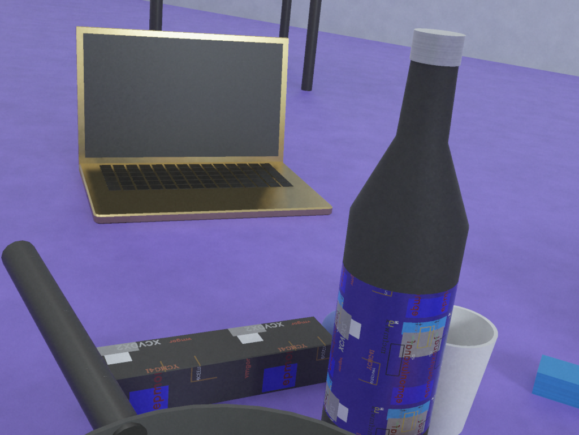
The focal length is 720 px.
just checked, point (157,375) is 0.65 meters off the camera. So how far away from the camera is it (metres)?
0.65 meters
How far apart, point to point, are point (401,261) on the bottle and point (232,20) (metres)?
approx. 3.58 meters
